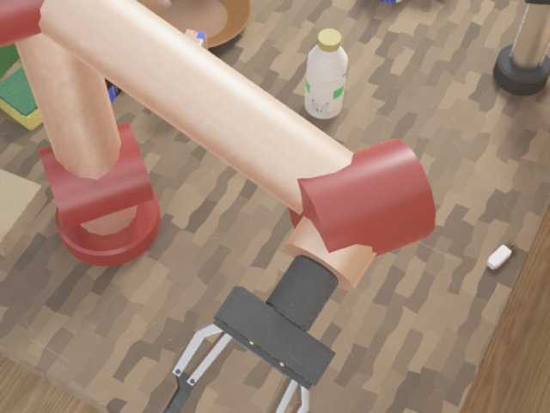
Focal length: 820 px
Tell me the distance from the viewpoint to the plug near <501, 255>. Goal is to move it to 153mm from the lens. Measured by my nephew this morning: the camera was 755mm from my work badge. 1035mm
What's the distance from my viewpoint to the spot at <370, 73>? 1217mm
